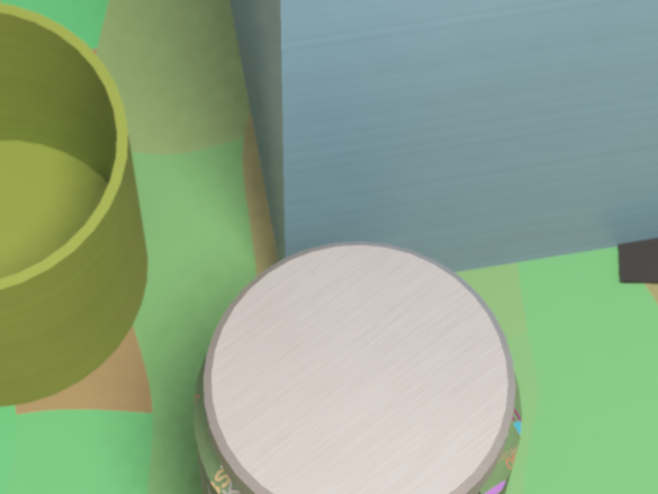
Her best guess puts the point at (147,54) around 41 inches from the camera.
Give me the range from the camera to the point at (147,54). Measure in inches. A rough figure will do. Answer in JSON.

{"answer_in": 26}

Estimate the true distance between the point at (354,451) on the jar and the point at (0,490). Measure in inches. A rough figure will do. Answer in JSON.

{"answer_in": 7}

